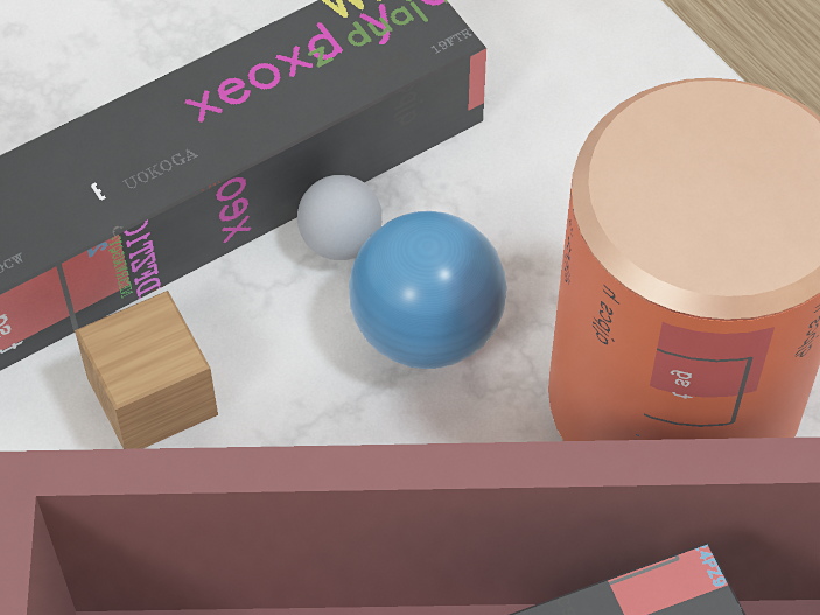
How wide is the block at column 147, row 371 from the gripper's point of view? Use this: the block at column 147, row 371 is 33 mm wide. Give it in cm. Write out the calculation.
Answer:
Real span ≈ 3.3 cm, as given
Answer: 3.3 cm
